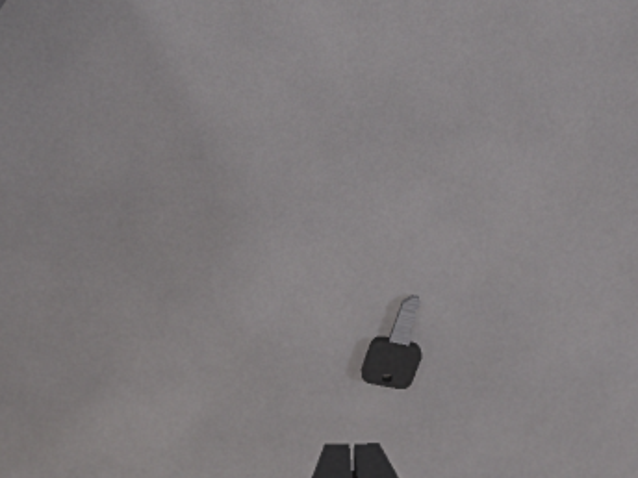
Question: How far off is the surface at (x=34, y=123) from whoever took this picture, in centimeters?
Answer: 18.2 centimeters

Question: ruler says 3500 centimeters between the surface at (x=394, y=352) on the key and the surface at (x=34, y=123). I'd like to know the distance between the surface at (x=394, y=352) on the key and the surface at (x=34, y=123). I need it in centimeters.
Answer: About 14 centimeters, going by the photo. Is 3500 centimeters a typo?

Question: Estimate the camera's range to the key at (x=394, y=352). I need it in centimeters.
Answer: 22.1 centimeters

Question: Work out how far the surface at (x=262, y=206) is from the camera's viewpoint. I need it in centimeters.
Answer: 19.6 centimeters

